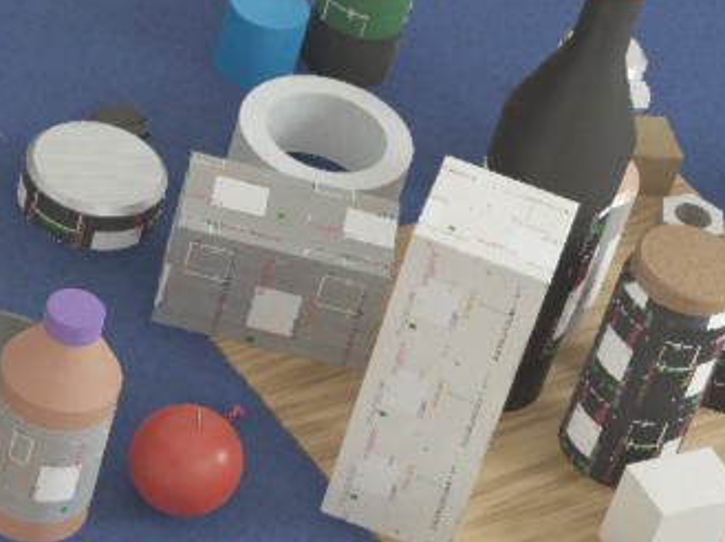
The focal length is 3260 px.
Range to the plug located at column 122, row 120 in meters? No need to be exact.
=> 2 meters or so.
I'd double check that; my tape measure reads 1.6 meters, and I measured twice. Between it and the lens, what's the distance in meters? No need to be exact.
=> Depth: 1.6 meters.
